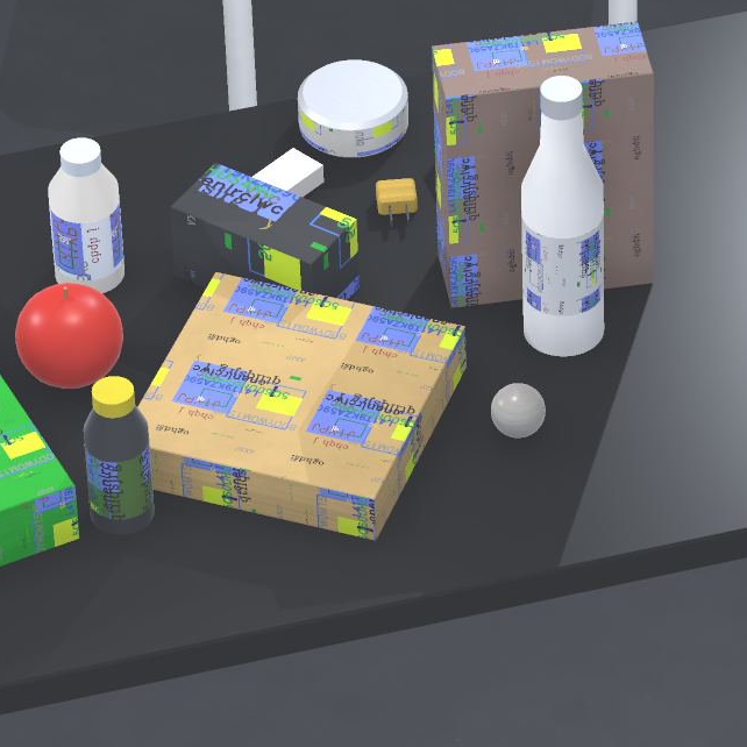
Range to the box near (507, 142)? 4.35 meters
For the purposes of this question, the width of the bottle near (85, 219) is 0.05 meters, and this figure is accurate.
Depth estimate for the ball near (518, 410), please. 4.16 meters
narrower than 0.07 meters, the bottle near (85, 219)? yes
